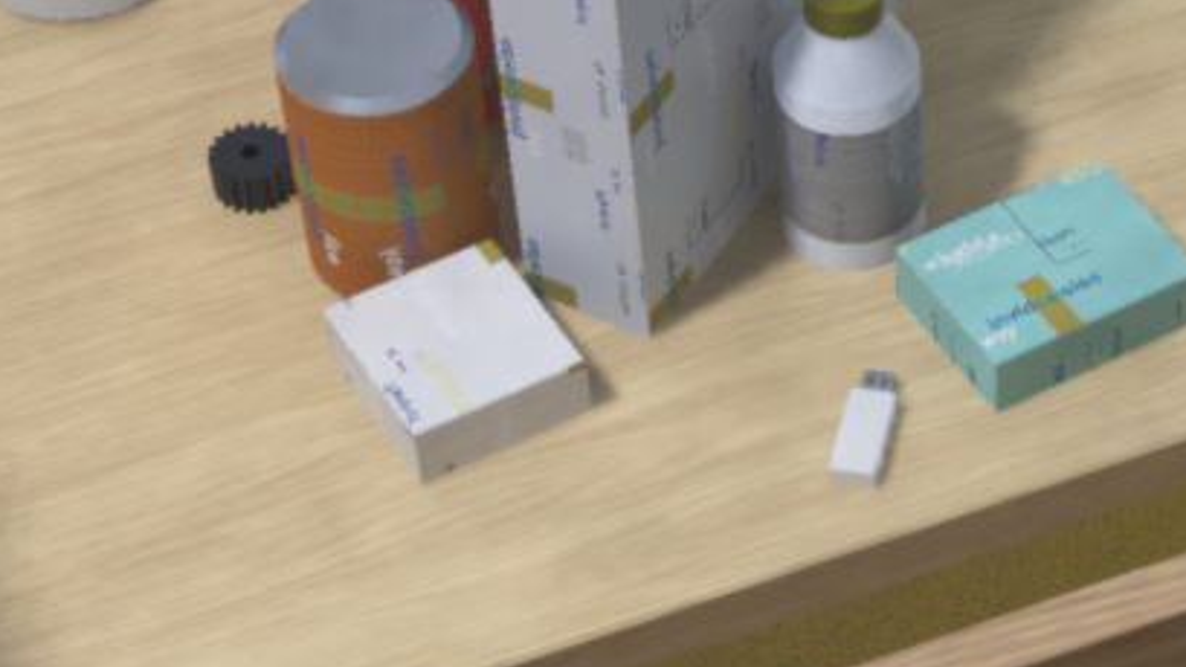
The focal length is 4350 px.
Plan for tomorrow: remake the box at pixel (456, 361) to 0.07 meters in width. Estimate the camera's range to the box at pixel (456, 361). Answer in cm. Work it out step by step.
Physical span ≈ 7.6 cm
Edge pixels: (363, 401), (549, 319)
Span in the image = √((549 − 363)² + (401 − 319)²) = 203 px
Depth = focal length × physical span ÷ span in the image = 4350 × 7.6 ÷ 203 = 162.9 cm
